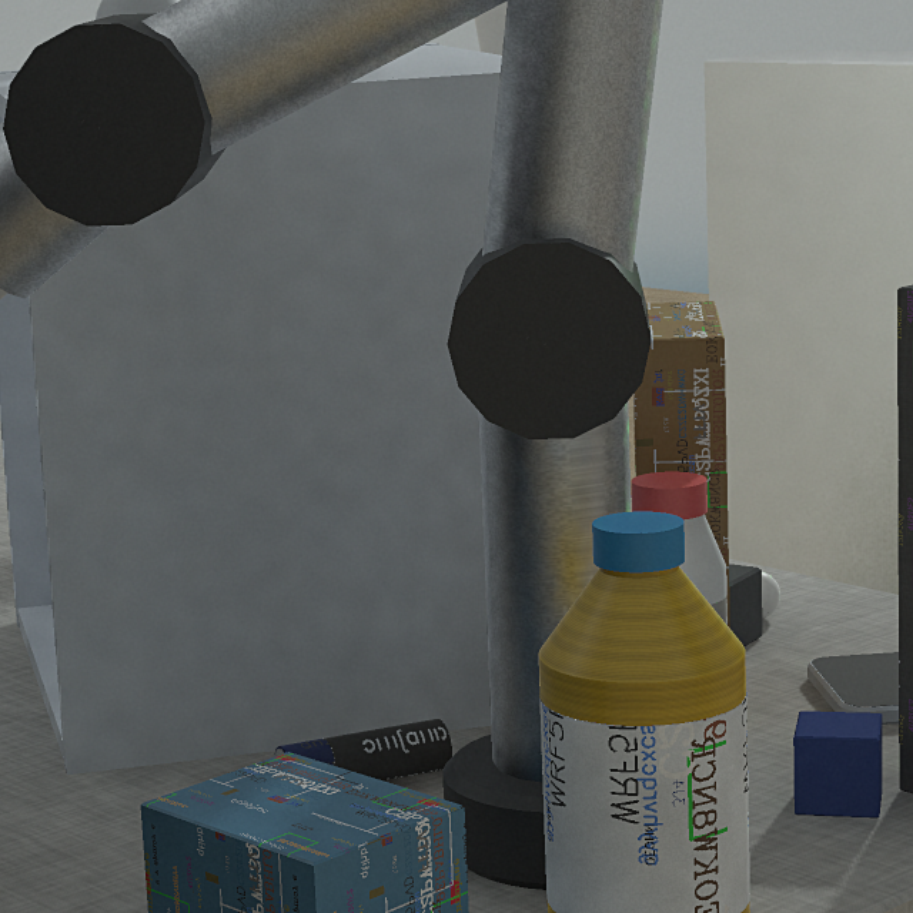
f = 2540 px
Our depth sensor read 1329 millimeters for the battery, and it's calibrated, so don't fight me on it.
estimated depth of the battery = 1329 millimeters
